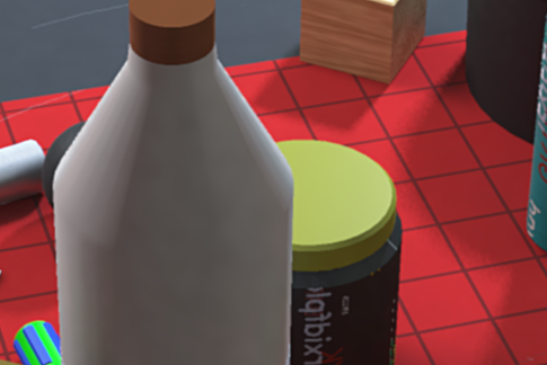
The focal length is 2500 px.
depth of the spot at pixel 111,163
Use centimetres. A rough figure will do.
around 88 centimetres

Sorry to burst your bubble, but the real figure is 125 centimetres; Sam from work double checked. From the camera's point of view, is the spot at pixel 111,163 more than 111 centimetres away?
yep

